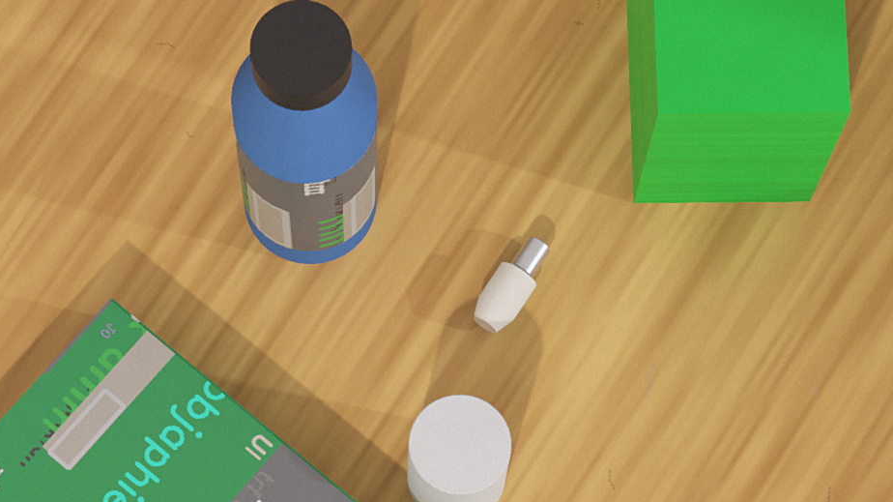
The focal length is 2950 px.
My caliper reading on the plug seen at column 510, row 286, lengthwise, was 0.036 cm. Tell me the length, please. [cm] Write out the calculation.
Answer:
0.036 cm can't be right, so I'll go by the picture.
Depth ≈ 98.2 cm
Edge pixels: (483, 327), (542, 239)
Size in the image = √((542 − 483)² + (327 − 239)²) = 106 px
True size = depth × size in the image / focal length = 98.2 × 106 / 2950 = 3.5 cm
